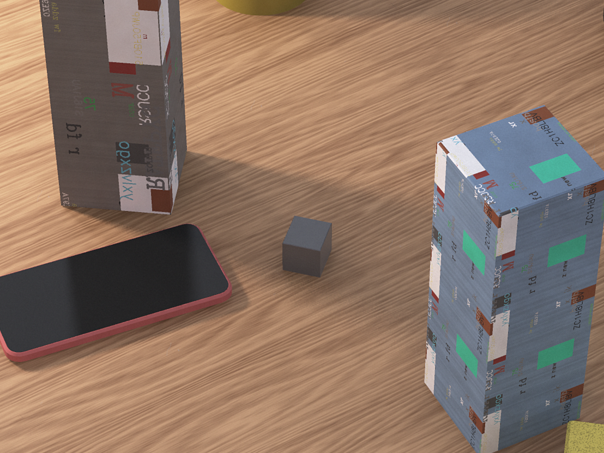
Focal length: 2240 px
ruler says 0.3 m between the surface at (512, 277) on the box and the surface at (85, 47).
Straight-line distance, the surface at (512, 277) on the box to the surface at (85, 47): 0.3 m.
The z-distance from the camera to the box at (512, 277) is 1.1 m.
